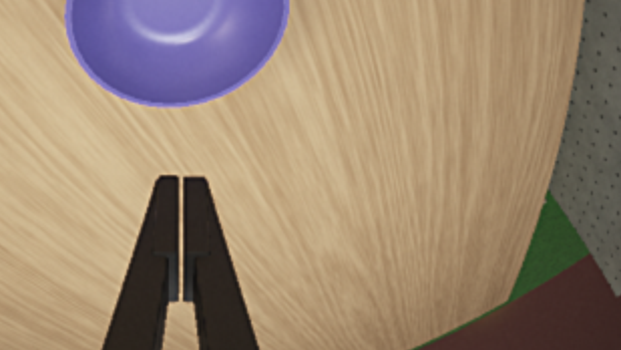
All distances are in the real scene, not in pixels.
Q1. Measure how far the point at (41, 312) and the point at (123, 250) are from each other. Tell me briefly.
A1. The distance is about 5.6 inches.

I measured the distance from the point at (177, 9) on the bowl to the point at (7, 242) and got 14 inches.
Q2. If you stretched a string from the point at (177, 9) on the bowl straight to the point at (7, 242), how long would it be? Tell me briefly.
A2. Straight line: 14 inches.

